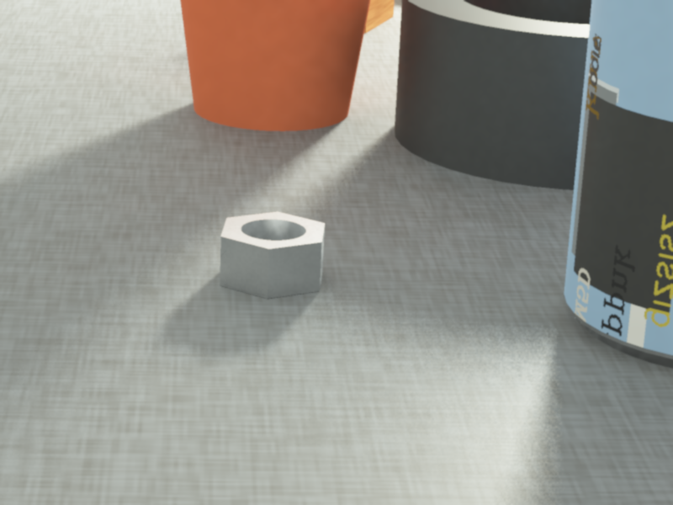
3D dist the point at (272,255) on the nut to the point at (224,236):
1.4 cm.
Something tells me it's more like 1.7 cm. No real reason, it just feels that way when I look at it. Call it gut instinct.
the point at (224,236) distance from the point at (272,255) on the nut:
1.4 cm.
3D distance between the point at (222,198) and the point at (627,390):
16.3 cm.
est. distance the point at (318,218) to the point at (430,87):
7.6 cm.
